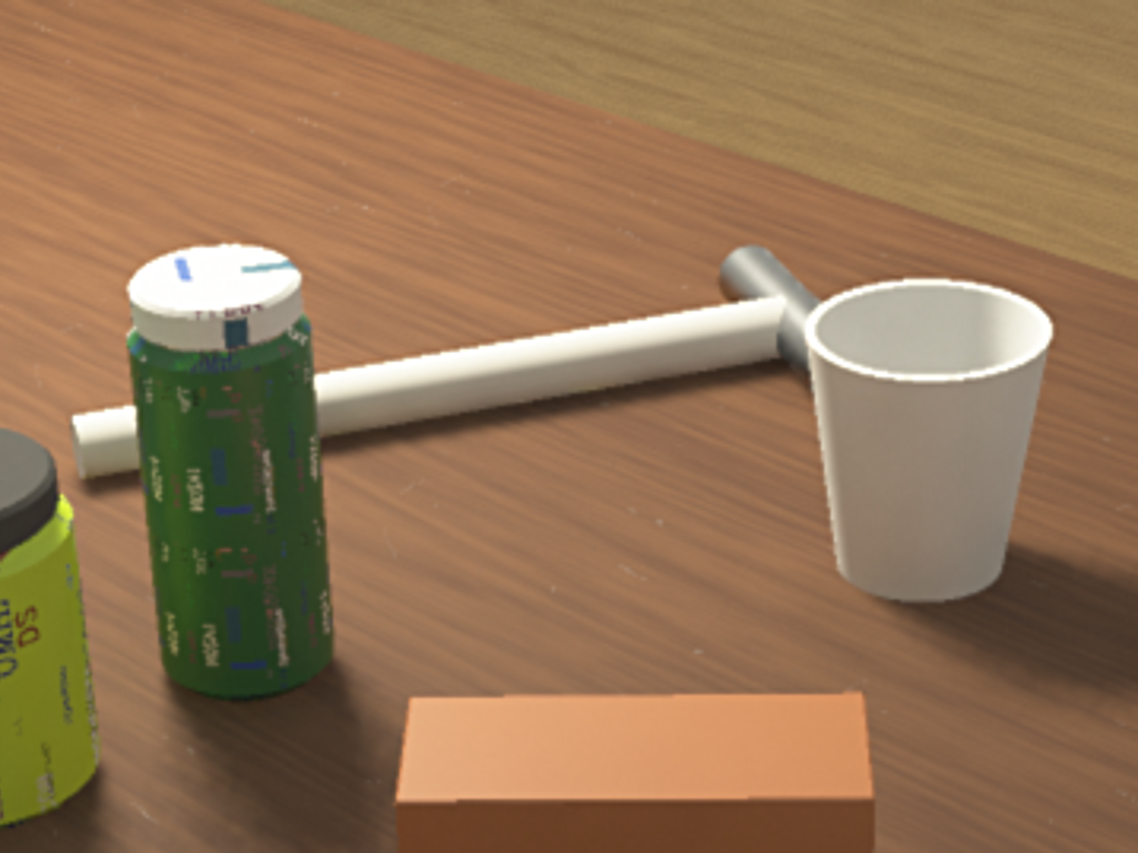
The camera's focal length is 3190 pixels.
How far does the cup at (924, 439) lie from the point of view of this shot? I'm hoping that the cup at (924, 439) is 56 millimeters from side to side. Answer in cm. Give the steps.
Real size ≈ 7.1 cm
Edge pixels: (821, 453), (1028, 427)
Apparent size = √((1028 - 821)² + (453 - 427)²) = 209 px
Distance = focal length · real size / apparent size = 3190 · 7.1 / 209 = 108.4 cm
